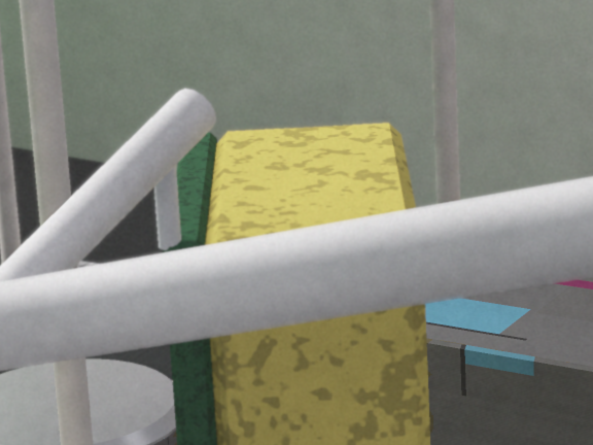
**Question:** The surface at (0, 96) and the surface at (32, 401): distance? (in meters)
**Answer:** 0.211 m

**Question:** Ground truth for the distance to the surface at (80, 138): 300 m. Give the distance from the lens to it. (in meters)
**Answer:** It looks closer to 4.06 m, so I'd double-check that 300 m.

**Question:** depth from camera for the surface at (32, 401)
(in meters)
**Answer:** 0.716 m

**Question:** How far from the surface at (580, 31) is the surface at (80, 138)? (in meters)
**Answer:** 1.156 m

